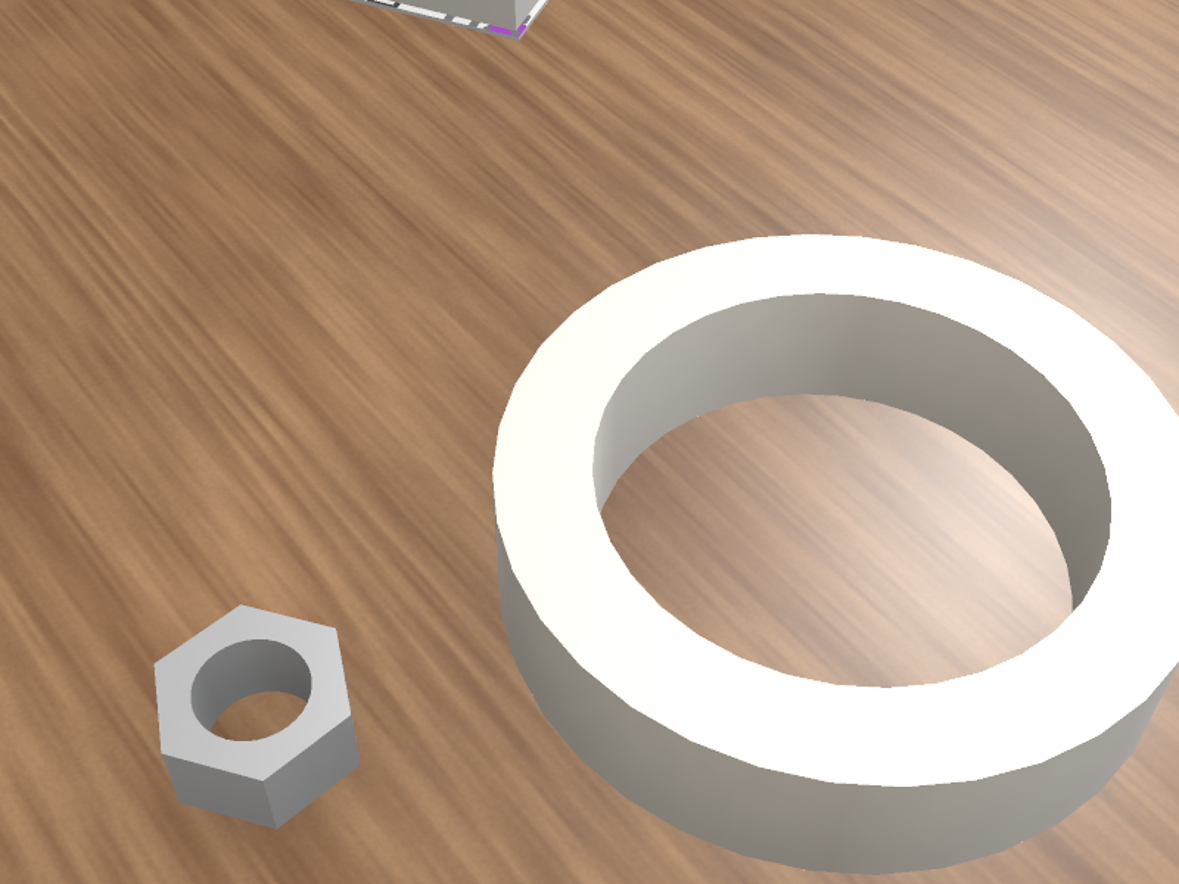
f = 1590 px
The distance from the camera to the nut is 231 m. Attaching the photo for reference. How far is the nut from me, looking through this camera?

Roughly 231 millimetres. The 231 m figure must have the wrong number or unit.

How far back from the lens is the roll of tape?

204 millimetres.

